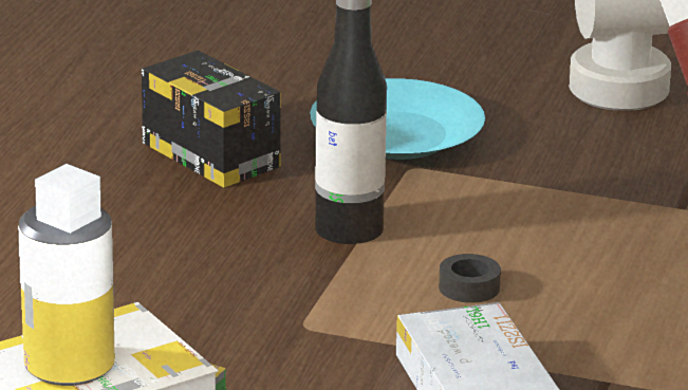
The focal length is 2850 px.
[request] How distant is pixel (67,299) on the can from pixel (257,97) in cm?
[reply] 57 centimeters
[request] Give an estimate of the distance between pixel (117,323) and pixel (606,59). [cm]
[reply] 75 centimeters
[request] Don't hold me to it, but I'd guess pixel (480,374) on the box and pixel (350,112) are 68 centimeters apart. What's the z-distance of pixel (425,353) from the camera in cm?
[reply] 222 centimeters
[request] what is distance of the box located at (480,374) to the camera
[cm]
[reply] 220 centimeters
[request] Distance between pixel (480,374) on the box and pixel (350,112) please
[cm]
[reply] 31 centimeters
